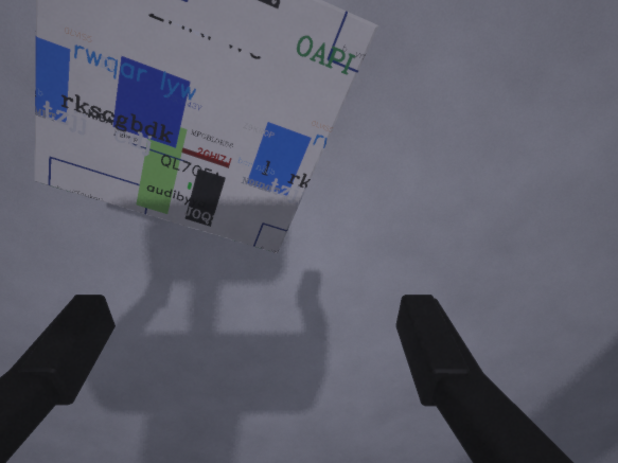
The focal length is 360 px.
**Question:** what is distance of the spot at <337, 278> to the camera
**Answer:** 233 mm

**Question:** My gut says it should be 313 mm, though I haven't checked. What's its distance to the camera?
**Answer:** 233 mm

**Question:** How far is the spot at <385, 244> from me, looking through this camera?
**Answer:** 220 mm

